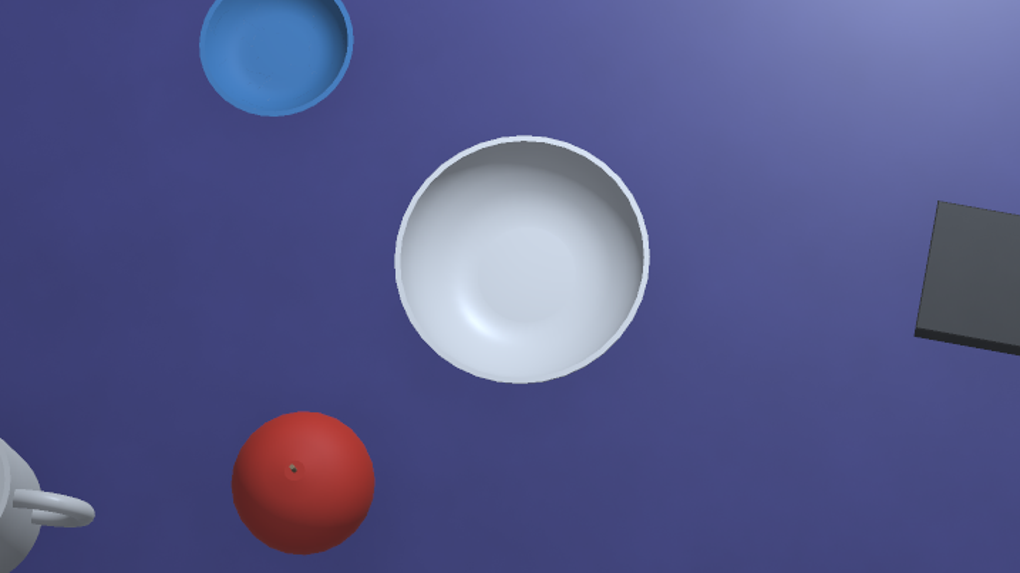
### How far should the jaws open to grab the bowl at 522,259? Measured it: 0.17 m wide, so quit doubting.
0.17 m

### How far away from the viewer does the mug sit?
2.32 m

